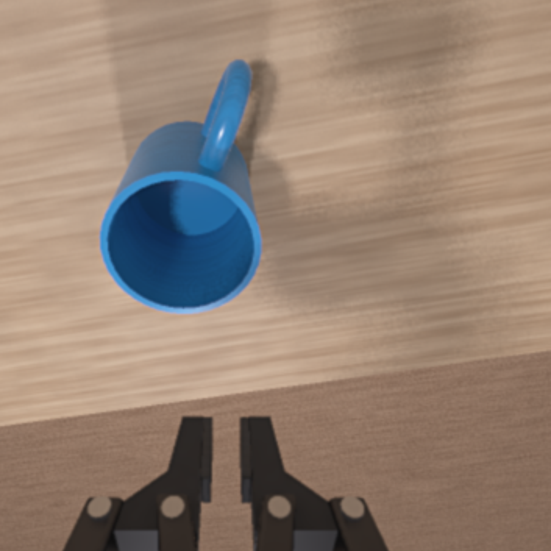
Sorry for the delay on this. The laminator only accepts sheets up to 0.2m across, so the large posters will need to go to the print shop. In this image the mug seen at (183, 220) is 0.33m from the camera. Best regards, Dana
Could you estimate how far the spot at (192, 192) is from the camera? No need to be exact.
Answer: The depth is 0.32m.
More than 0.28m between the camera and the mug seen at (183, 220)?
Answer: yes
